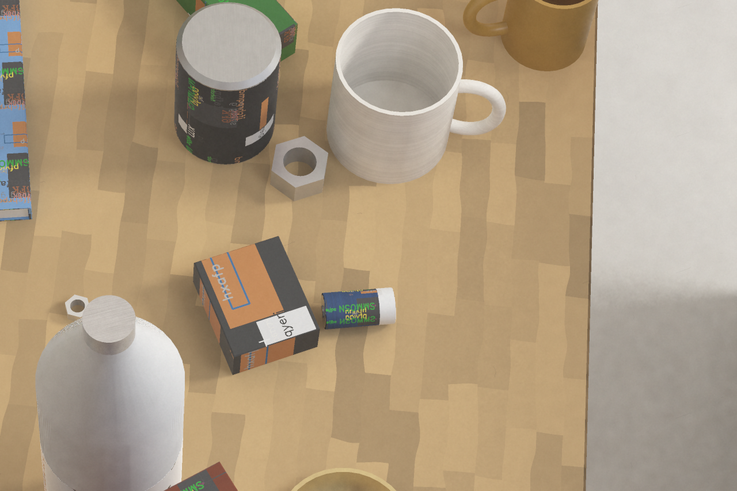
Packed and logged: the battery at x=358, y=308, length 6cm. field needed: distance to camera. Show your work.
Actual size = 6.0 cm (from the question)
Endpoints: (320, 311), (395, 305)
Size in the image = √((395 − 320)² + (311 − 305)²) = 75 px
Focal length ≈ 2420 px
Distance from the camera = focal length × actual size ÷ size in the image = 2420 × 6.0 ÷ 75 = 193.6 cm
